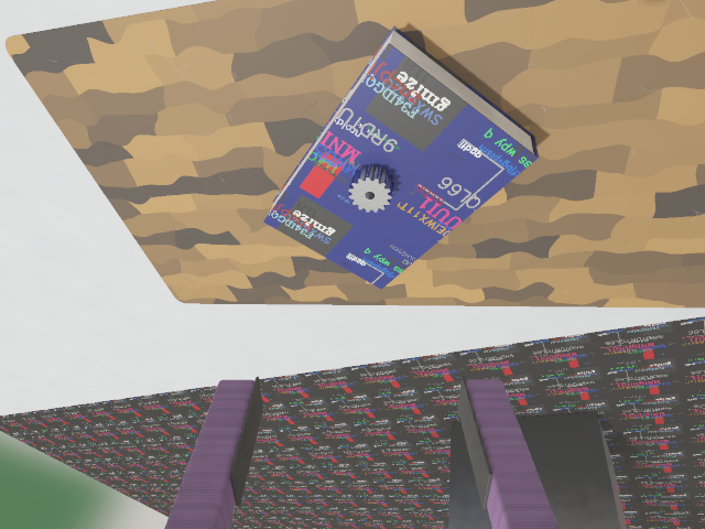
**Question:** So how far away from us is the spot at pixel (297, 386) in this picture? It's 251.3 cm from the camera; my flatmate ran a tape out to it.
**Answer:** 251.3 cm

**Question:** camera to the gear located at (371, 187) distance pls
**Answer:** approximately 36.3 cm

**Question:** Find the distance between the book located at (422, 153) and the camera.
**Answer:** approximately 35.5 cm

